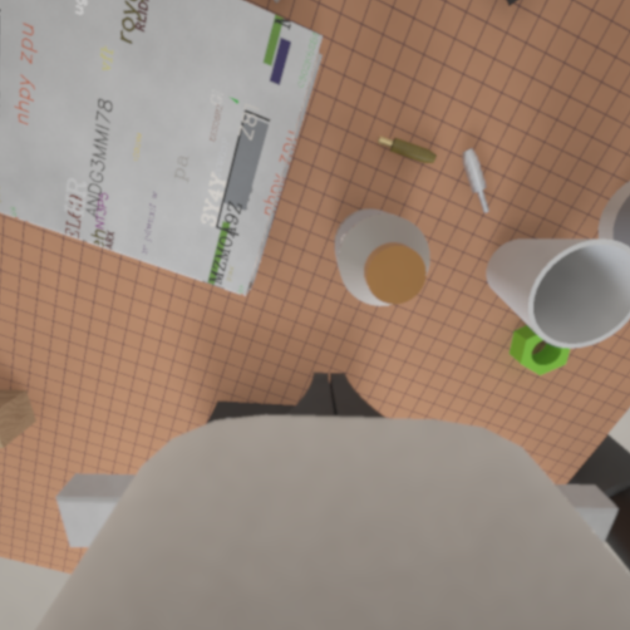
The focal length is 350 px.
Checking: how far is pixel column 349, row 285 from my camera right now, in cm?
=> about 21.2 cm
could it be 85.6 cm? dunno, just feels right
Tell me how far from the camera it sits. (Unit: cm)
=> about 21.2 cm
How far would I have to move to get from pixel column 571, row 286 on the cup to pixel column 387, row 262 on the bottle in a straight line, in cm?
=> about 17.5 cm
